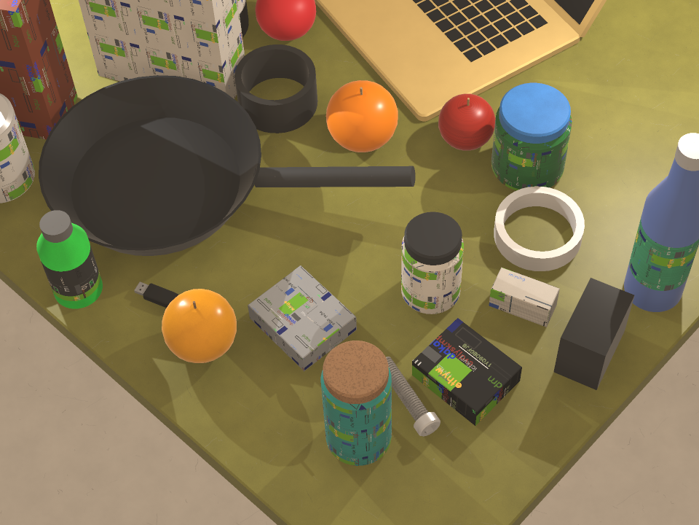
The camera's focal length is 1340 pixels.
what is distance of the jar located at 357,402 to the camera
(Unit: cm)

About 117.2 centimetres

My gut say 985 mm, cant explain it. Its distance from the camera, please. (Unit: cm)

About 117.2 centimetres

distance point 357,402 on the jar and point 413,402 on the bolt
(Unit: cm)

About 13.3 centimetres

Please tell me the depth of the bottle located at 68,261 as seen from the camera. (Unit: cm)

About 131.9 centimetres

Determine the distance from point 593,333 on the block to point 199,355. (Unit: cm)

About 38.1 centimetres

